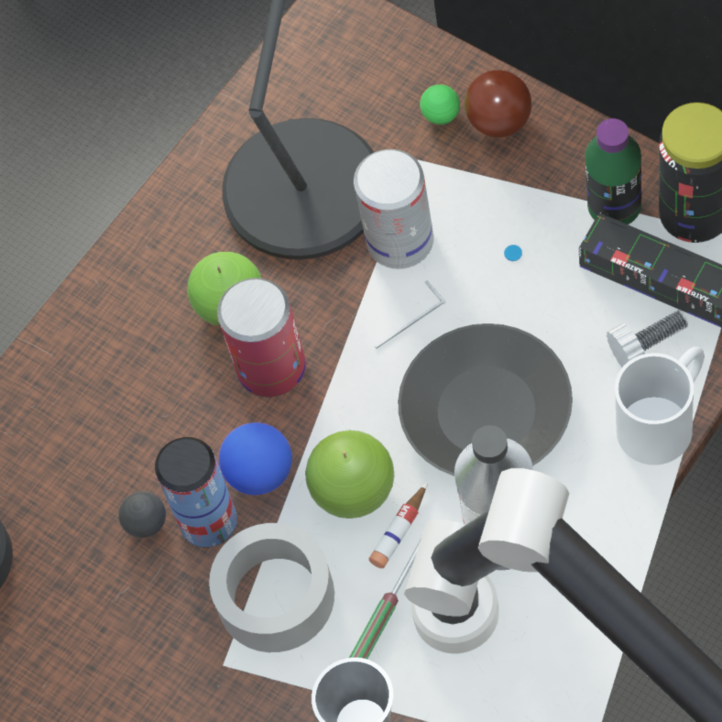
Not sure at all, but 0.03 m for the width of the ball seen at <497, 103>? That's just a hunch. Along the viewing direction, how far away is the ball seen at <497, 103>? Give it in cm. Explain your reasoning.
Real size ≈ 6.5 cm
Opposite edges: (464, 103), (530, 103)
Apparent size = 530 - 464 = 66 px
Focal length ≈ 2430 px
Distance from the camera = focal length · real size / apparent size = 2430 · 6.5 / 66 = 239.3 cm
